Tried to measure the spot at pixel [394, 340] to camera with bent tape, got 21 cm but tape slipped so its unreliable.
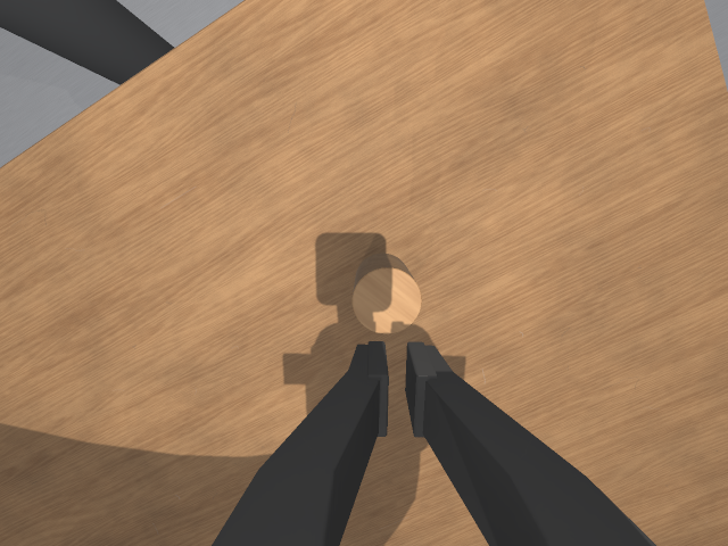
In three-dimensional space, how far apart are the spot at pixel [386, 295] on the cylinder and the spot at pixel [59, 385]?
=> 28 cm
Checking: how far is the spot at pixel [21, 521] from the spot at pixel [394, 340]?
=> 38.2 cm
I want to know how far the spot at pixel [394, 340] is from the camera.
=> 23.4 cm
